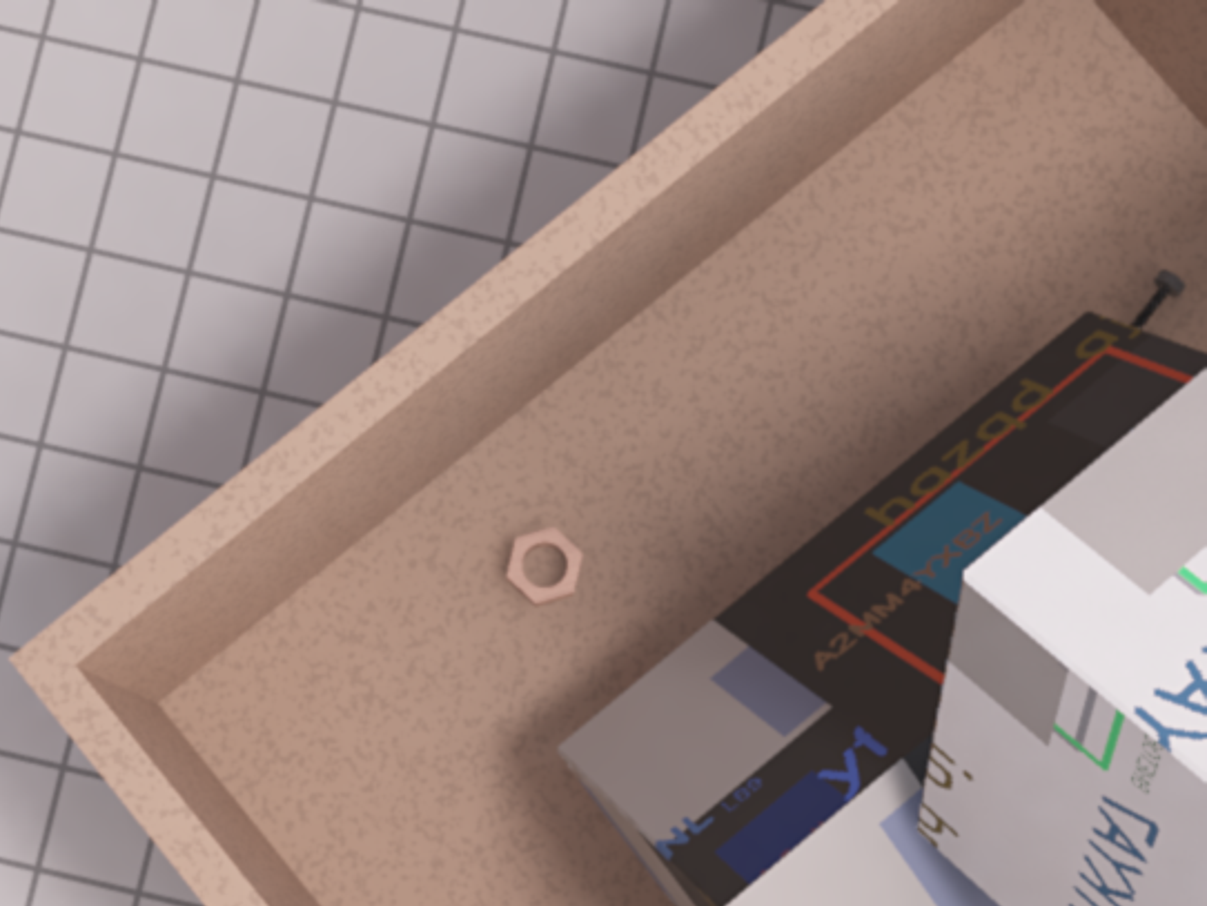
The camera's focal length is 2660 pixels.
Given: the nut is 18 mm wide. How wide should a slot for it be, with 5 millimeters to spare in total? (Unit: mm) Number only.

23

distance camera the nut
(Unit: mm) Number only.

633

